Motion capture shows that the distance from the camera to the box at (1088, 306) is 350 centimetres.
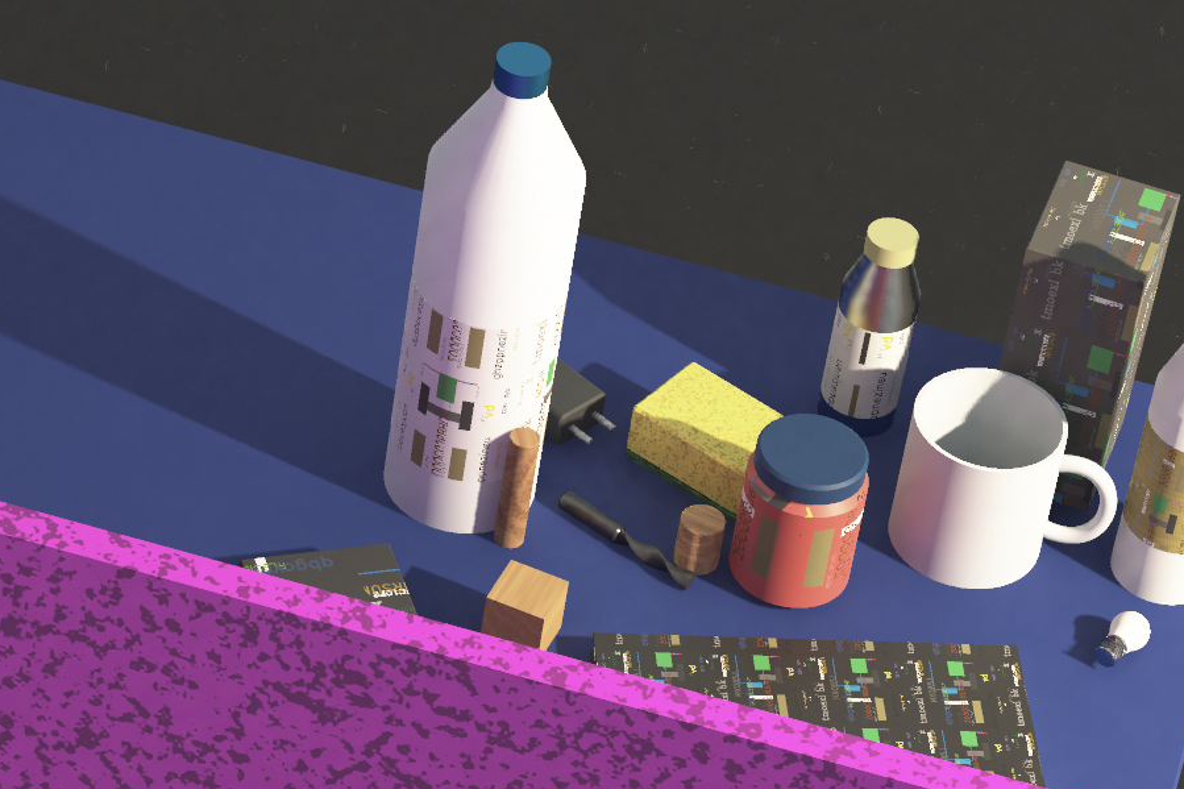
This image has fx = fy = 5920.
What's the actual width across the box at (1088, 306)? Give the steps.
Depth ≈ 350.0 cm (given)
Opposite edges: (1015, 297), (1145, 329)
Apparent size = √((1145 − 1015)² + (329 − 297)²) = 134 px
Real size = depth × apparent size / focal length = 350.0 × 134 / 5920 = 7.9 cm
